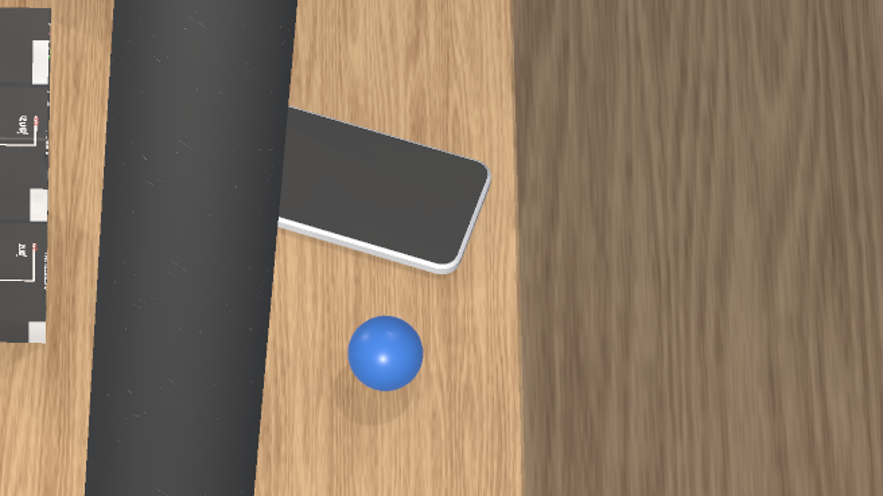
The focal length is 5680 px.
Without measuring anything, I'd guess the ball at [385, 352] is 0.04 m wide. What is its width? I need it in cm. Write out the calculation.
Depth ~ 297.9 cm
Endpoints: (347, 353), (421, 353)
Span in pixels = 421 - 347 = 74 px
Real span = depth * span in pixels / focal length = 297.9 * 74 / 5680 = 3.9 cm
